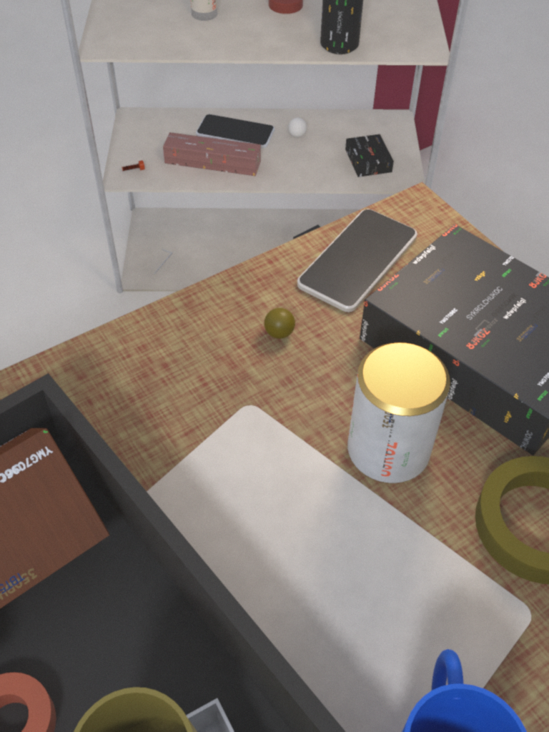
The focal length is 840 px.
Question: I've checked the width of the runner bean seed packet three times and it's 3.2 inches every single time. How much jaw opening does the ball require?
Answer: 1.2 inches

